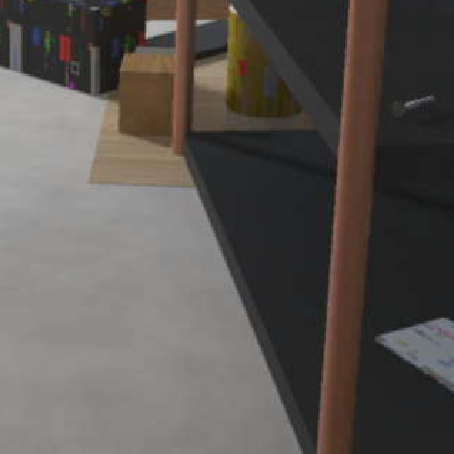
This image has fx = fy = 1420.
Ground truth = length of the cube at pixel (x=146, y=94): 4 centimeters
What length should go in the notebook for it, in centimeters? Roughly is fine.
4 centimeters.
